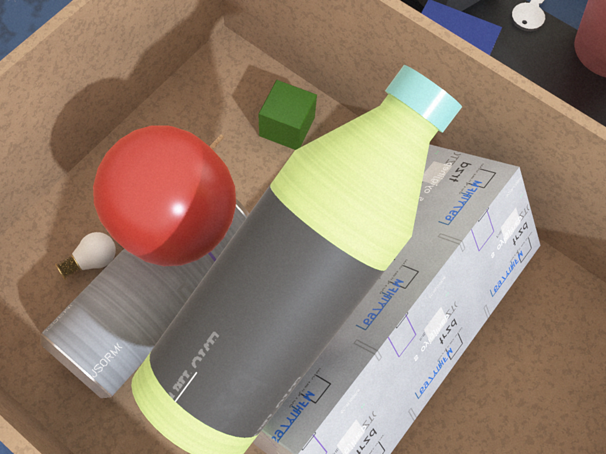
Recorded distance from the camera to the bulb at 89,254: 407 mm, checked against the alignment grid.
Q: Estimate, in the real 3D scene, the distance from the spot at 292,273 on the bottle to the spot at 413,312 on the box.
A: 86 mm.
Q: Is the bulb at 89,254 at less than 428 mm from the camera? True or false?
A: True.
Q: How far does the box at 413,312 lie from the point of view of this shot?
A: 333 mm.
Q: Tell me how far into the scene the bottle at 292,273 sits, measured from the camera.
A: 269 mm.
